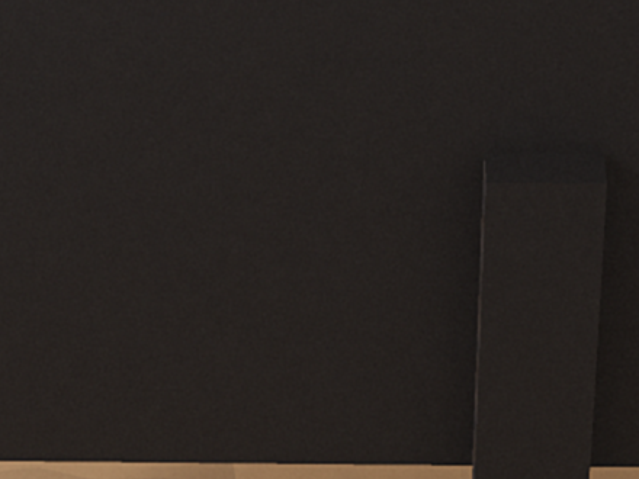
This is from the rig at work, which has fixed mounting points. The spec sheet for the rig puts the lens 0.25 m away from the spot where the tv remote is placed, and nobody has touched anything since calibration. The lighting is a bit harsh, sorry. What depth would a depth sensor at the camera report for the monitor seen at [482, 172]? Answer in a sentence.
The monitor seen at [482, 172] sits 1.93 m from the camera.
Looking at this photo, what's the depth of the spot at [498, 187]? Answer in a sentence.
Relative to the camera, the spot at [498, 187] sits at a depth of 1.9 m.
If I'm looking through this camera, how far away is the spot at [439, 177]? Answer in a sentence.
Seen from the camera, the spot at [439, 177] lies at a depth of 1.93 m.
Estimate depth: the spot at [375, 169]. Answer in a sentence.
Seen from the camera, the spot at [375, 169] lies at a depth of 1.93 m.
